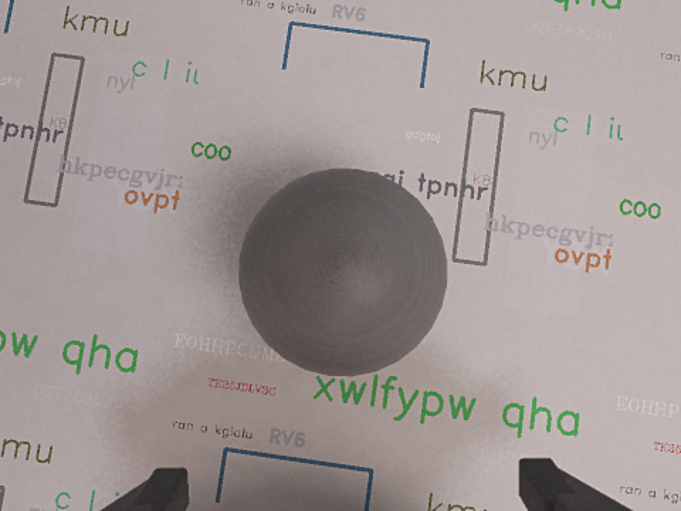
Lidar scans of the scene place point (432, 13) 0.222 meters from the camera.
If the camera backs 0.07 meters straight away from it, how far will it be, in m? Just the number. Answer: 0.292
